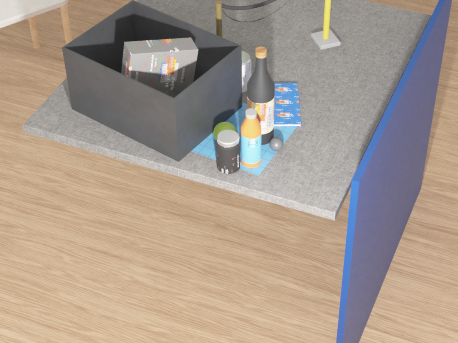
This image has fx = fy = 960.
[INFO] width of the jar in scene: 6 centimetres
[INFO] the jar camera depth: 256 centimetres
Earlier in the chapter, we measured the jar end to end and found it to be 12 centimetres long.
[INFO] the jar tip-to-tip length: 12 centimetres
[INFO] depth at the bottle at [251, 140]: 254 centimetres
